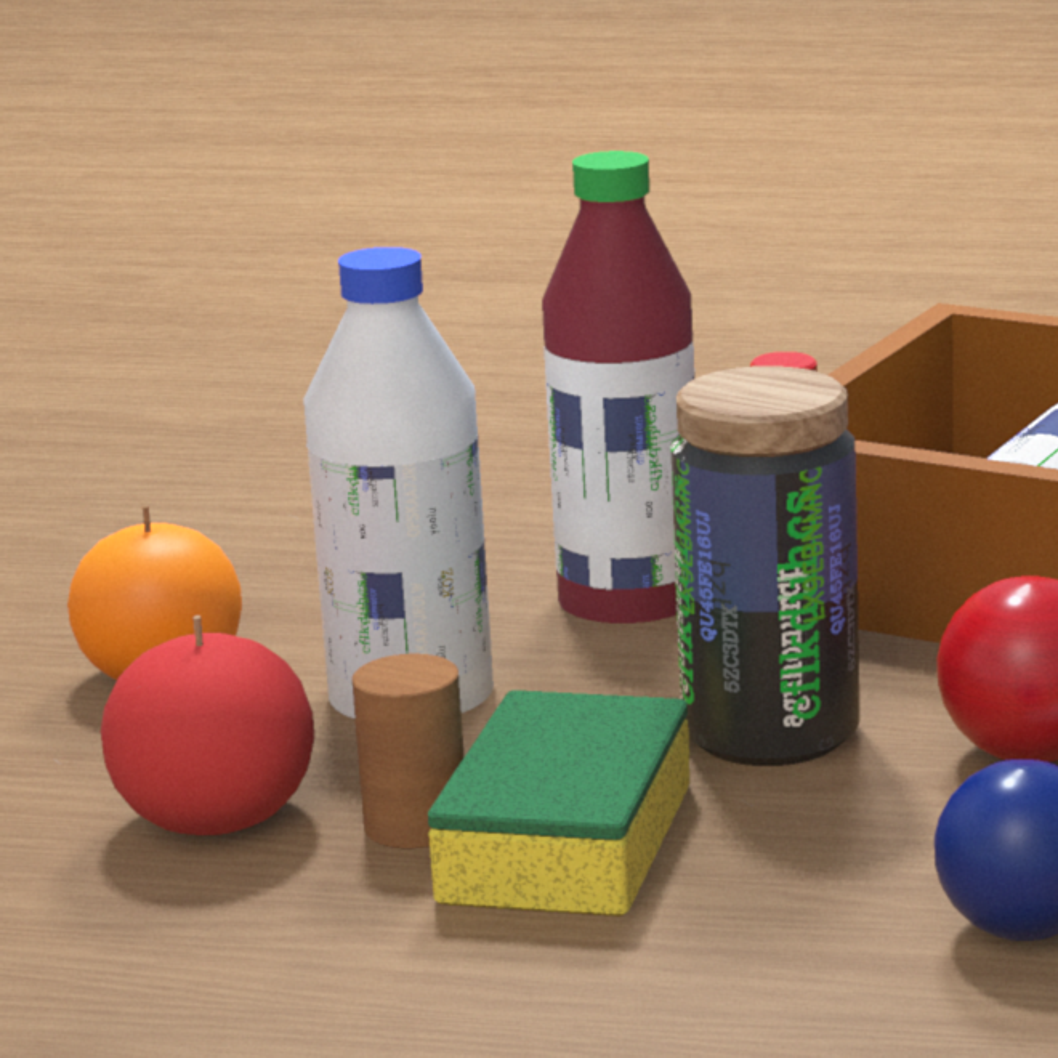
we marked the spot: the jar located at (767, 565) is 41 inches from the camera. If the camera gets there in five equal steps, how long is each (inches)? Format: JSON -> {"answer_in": 8.2}
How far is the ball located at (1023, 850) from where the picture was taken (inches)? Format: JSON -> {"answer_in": 36.1}
